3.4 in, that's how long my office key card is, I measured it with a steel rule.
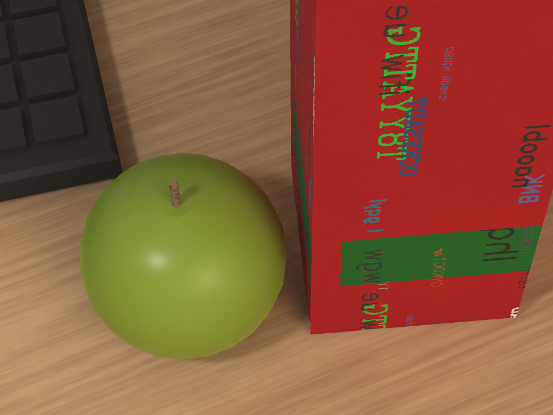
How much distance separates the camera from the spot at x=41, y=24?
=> ~18.3 in.
